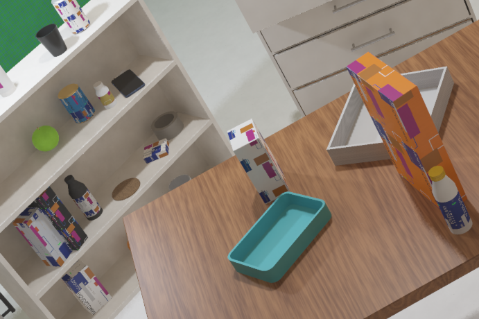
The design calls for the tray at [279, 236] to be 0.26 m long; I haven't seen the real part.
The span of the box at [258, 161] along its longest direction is 0.18 m.
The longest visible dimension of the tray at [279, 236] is 0.22 m.
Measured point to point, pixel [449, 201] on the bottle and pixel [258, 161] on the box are 0.51 m apart.
